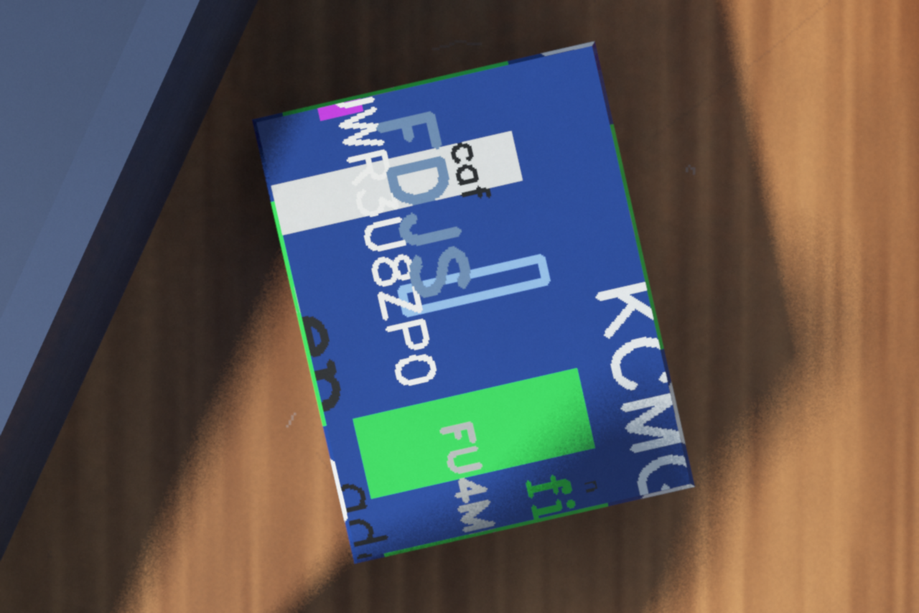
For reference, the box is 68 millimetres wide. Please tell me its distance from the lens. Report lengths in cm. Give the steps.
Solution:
Actual span ≈ 6.8 cm (your figure)
Endpoints: (303, 341), (644, 264)
Apparent span = √((644 − 303)² + (341 − 264)²) = 350 px
Focal length ≈ 2260 px
Distance = focal length × actual span / apparent span = 2260 × 6.8 / 350 = 43.9 cm
